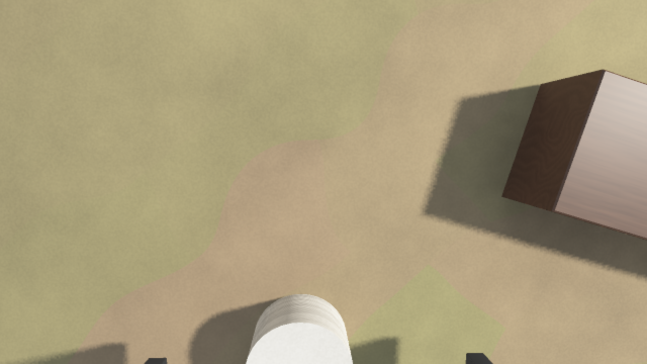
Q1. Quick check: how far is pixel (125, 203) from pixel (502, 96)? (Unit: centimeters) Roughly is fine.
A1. About 13 cm.

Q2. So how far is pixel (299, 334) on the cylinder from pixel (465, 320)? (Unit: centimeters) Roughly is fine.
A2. Around 6 cm.

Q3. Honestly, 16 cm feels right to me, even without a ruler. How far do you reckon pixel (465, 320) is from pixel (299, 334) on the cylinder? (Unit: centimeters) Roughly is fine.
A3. The distance is about 6 cm.

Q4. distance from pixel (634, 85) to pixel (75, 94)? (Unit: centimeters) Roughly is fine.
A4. 16 cm or so.

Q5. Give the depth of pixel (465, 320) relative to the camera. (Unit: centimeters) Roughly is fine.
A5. That's 13 cm.

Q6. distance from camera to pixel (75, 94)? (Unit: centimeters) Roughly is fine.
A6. It's about 12 cm away.

